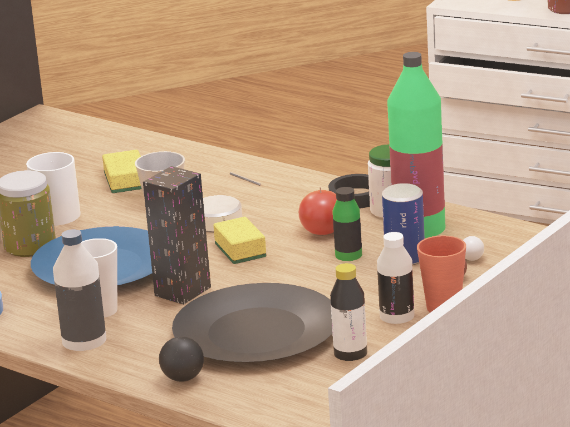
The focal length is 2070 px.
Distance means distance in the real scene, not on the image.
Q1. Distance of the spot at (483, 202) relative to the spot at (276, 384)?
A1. They're about 6.6 ft apart.

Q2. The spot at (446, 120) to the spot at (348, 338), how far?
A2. The distance is about 6.3 ft.

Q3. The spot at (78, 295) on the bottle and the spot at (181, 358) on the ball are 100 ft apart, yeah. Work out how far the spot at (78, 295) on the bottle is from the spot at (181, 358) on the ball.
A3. Roughly 0.7 ft. The 100 ft figure must have the wrong number or unit.

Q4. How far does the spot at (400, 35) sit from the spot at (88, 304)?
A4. The distance is about 10 ft.

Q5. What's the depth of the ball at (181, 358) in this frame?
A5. I'd say 9.9 ft.

